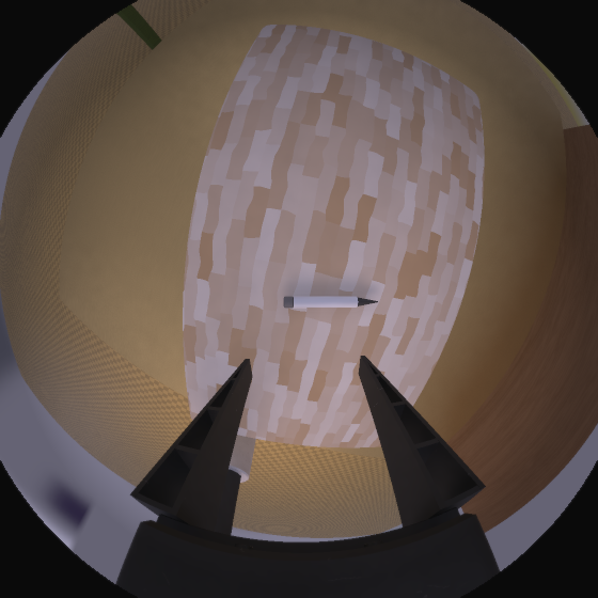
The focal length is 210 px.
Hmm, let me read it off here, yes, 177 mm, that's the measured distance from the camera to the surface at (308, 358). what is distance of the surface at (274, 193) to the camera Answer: Around 140 mm.
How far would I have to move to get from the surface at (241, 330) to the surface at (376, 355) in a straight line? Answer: Around 120 mm.
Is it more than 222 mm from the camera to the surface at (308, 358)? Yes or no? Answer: No.
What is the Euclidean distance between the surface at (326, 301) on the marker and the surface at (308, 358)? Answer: Around 55 mm.
